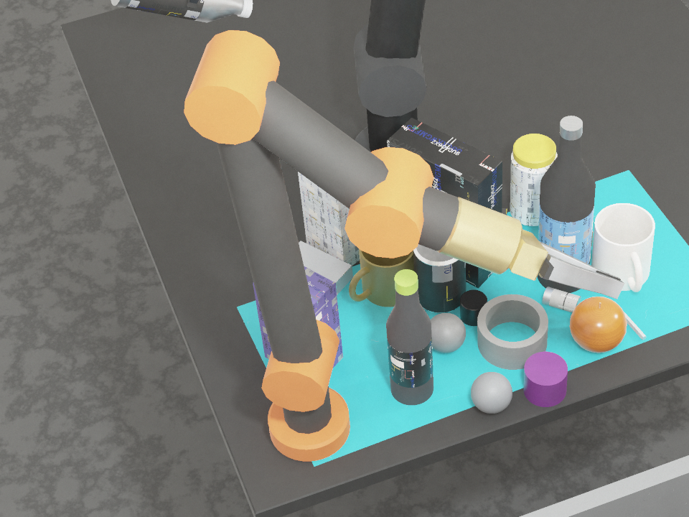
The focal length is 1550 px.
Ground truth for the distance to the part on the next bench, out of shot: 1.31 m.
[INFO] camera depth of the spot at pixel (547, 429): 2.86 m
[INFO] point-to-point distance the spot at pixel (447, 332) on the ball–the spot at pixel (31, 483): 1.05 m
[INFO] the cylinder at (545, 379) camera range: 2.09 m
